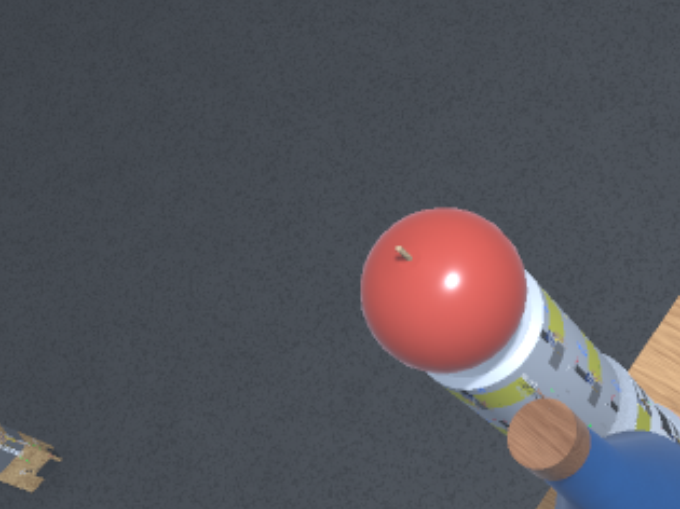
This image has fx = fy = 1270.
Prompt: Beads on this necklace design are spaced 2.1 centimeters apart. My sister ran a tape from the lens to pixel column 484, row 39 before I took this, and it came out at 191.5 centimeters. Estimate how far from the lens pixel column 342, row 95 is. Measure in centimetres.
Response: 200.7 centimeters.

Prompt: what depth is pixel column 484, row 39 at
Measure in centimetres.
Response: 191.5 centimeters.

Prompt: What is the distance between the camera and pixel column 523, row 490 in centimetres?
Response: 156.8 centimeters.

